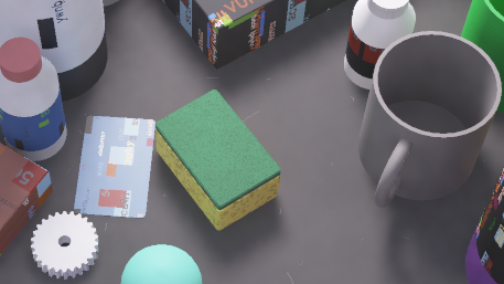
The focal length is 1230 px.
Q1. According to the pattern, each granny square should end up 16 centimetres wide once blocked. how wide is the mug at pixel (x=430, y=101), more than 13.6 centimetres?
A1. no

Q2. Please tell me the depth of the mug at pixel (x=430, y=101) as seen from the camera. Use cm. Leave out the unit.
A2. 95.7

